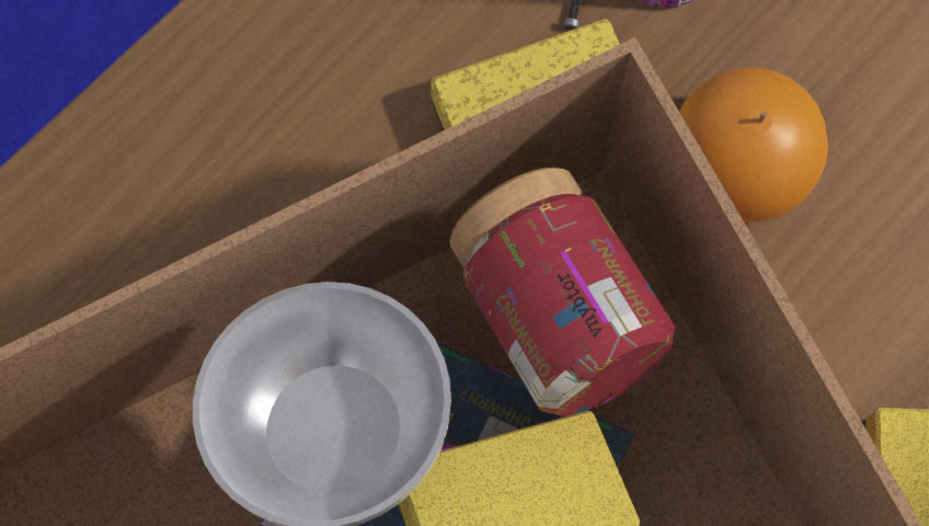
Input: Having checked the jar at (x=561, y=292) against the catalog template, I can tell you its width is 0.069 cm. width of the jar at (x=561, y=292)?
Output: That 0.069 cm doesn't fit this picture. I'd estimate 0.069 metres.
